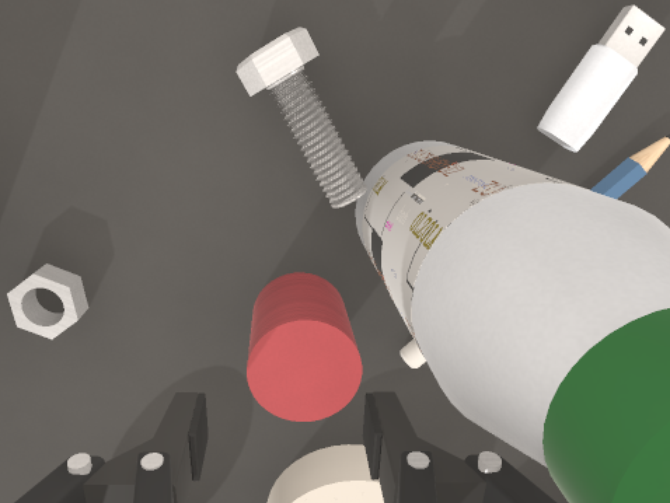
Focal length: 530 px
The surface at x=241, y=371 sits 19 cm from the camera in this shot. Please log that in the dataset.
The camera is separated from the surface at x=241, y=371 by 19 cm.
